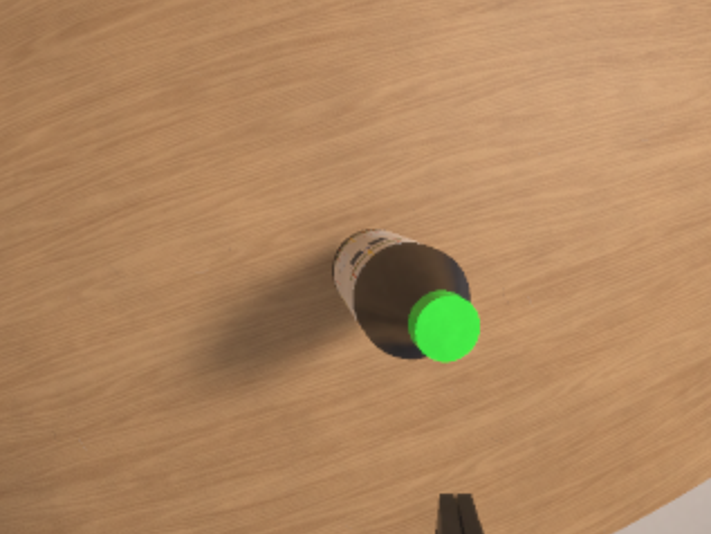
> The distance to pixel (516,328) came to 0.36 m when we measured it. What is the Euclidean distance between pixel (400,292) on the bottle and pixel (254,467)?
Approximately 0.199 m.
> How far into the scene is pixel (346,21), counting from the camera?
Approximately 0.317 m.
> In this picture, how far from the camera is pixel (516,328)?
0.36 m.
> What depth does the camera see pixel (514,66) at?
Approximately 0.336 m.
